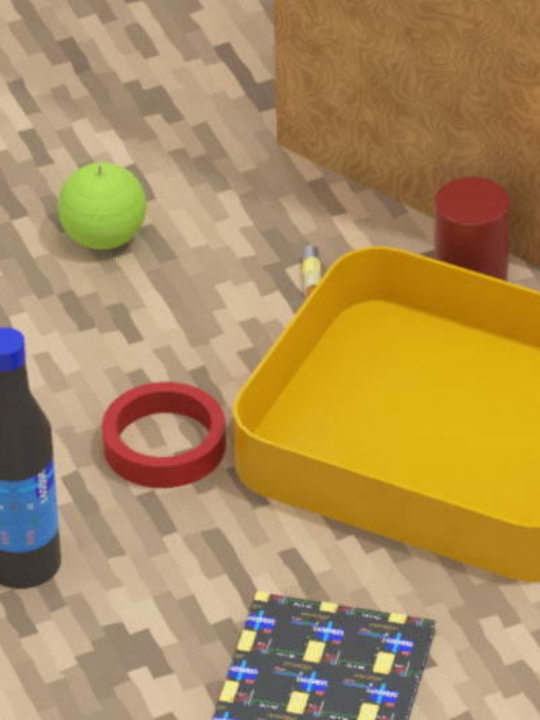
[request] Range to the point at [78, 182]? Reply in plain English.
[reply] Measured from the camera, the point at [78, 182] is 3.62 meters away.
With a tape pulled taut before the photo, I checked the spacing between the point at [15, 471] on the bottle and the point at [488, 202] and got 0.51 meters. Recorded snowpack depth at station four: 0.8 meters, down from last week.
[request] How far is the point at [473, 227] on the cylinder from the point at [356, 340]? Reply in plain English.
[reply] The Euclidean distance from the point at [473, 227] on the cylinder to the point at [356, 340] measures 0.14 meters.
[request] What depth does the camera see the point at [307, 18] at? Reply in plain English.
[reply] The point at [307, 18] is at a depth of 3.66 meters.
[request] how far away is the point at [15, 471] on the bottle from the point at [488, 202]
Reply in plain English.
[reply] Taking depth into account, the point at [15, 471] on the bottle and the point at [488, 202] are 0.51 meters apart.
